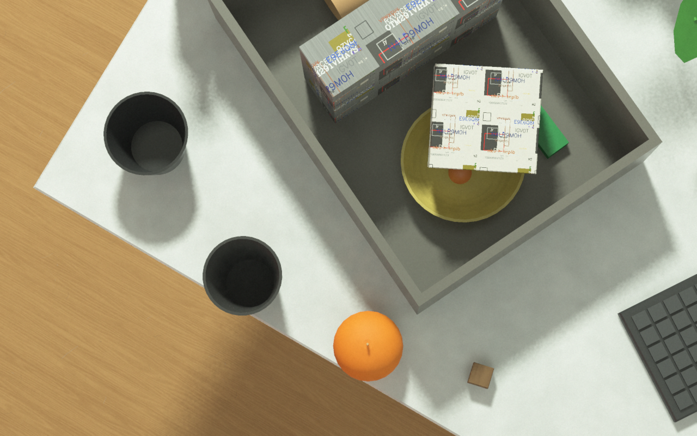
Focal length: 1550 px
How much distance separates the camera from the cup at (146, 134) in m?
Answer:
1.72 metres.
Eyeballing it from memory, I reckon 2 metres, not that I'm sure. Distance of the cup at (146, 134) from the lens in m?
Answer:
1.72 metres.
